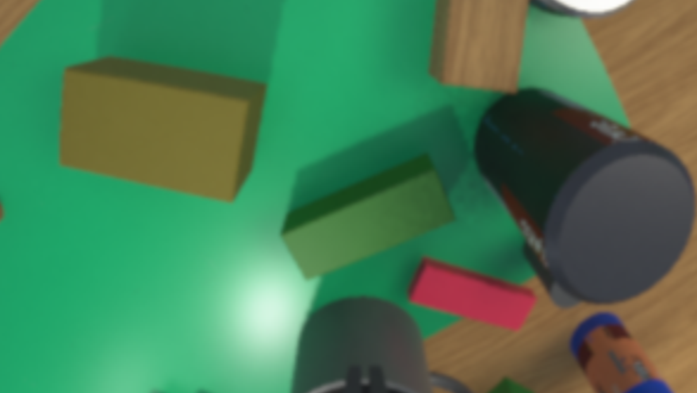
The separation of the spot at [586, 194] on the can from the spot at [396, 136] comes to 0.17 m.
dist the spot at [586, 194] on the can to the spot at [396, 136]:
0.17 m.
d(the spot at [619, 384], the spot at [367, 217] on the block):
0.23 m.
